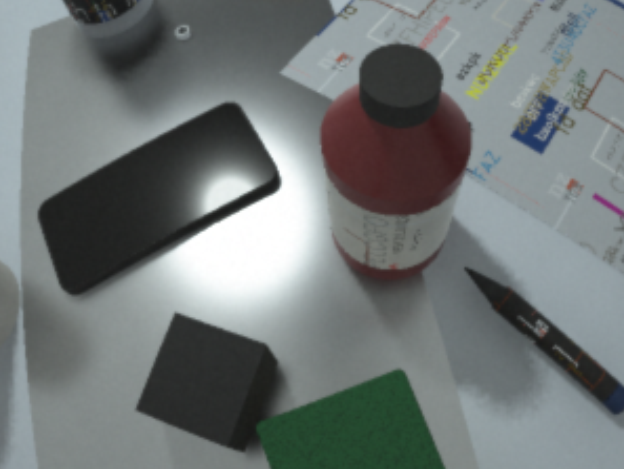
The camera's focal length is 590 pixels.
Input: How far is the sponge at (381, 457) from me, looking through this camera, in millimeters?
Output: Seen from the camera, the sponge at (381, 457) lies at a depth of 243 millimetres.
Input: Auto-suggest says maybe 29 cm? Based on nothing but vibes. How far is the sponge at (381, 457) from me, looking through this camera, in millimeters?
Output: The sponge at (381, 457) has a depth from the camera of 243 millimetres.
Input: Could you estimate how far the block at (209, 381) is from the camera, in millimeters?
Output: The range from the camera to the block at (209, 381) is 253 millimetres.
